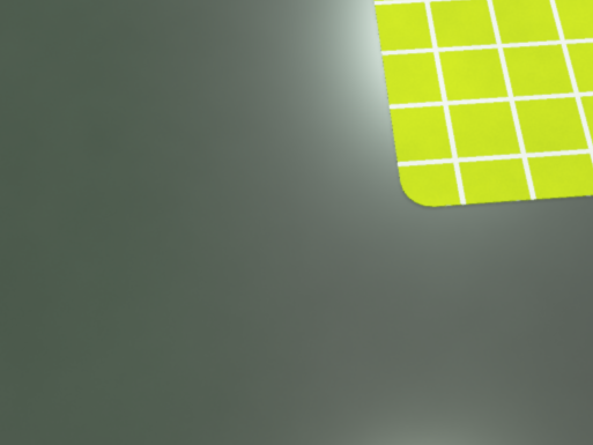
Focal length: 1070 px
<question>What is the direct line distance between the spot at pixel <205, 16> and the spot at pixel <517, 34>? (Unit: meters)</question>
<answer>From the spot at pixel <205, 16> to the spot at pixel <517, 34> it is 0.12 m.</answer>
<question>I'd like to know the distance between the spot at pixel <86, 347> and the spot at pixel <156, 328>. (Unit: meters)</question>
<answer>The 3D distance between the spot at pixel <86, 347> and the spot at pixel <156, 328> comes to 0.023 m.</answer>
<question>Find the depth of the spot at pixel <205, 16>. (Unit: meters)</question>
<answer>The range from the camera to the spot at pixel <205, 16> is 0.408 m.</answer>
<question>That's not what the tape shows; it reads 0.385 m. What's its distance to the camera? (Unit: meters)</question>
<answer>Relative to the camera, the spot at pixel <205, 16> sits at a depth of 0.385 m.</answer>
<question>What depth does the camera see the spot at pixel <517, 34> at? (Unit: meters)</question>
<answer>The depth of the spot at pixel <517, 34> is 0.379 m.</answer>
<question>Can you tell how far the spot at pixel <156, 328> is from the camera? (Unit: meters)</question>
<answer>The distance from the camera to the spot at pixel <156, 328> is 0.328 m.</answer>
